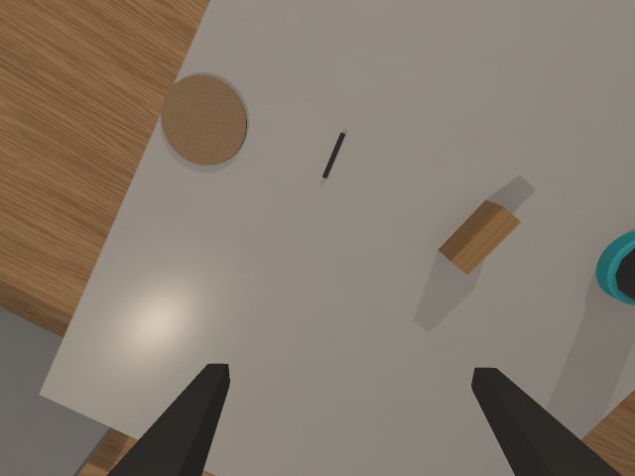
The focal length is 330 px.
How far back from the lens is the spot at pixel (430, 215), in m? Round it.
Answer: 0.4
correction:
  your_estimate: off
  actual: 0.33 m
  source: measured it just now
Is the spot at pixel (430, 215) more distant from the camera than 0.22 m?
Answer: Yes.
